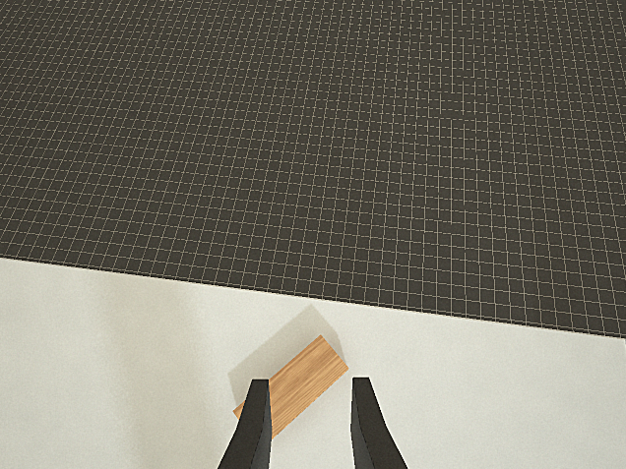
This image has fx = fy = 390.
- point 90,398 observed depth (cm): 40
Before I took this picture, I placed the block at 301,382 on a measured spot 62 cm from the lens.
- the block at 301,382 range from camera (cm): 62
